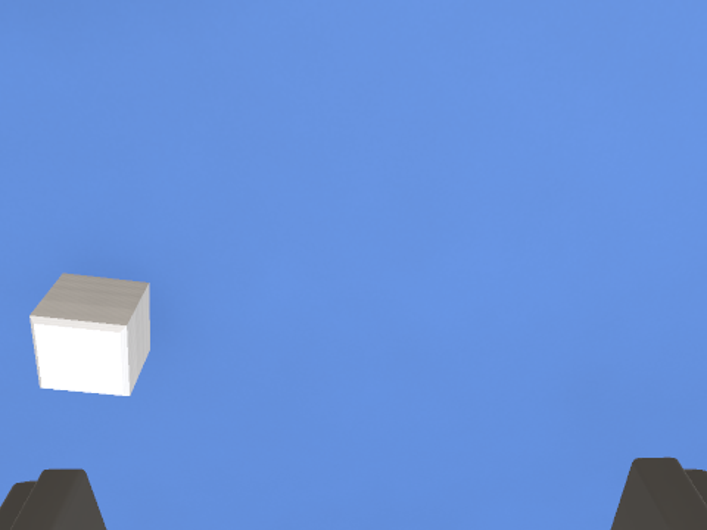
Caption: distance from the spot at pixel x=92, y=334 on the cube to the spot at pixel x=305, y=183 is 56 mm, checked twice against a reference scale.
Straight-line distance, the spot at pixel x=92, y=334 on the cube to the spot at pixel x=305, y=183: 56 mm.
